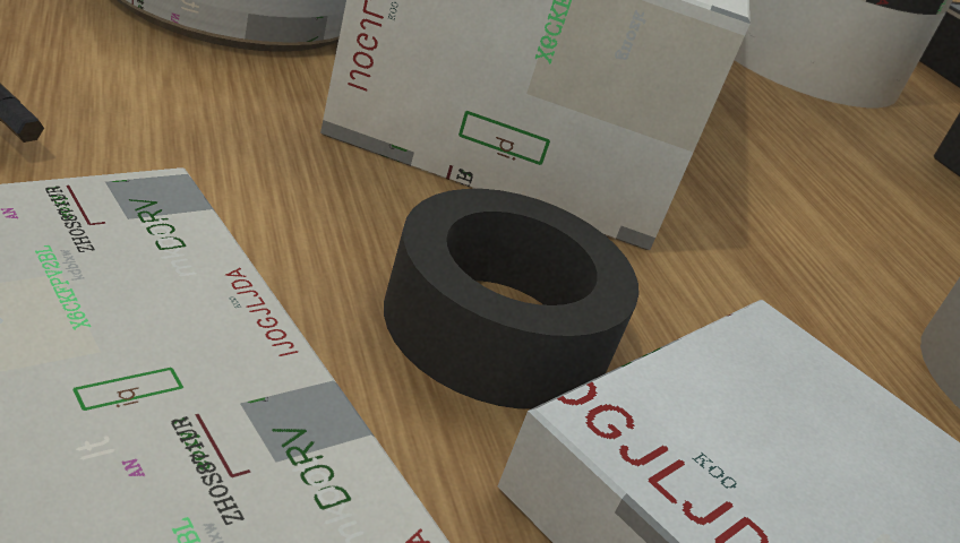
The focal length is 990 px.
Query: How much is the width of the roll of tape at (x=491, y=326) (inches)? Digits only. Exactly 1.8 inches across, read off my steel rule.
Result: 1.8
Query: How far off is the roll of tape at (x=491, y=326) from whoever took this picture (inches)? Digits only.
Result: 7
